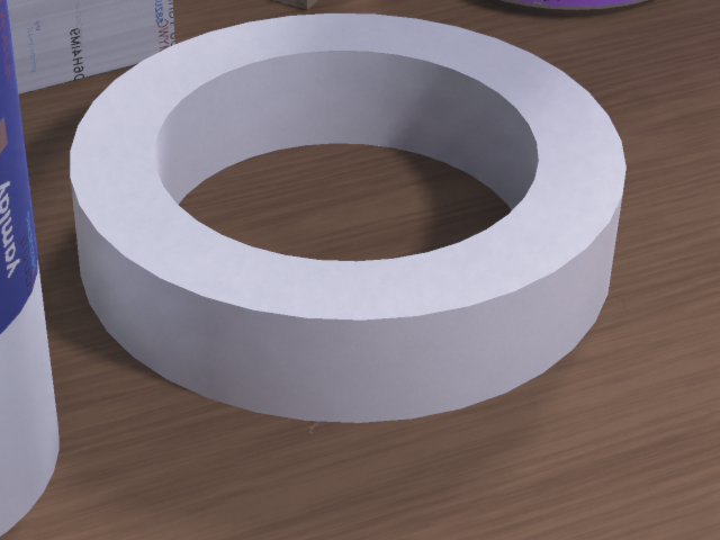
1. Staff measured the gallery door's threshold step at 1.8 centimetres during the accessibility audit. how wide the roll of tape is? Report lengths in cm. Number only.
10.3
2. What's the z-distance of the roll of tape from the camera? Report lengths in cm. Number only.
28.1
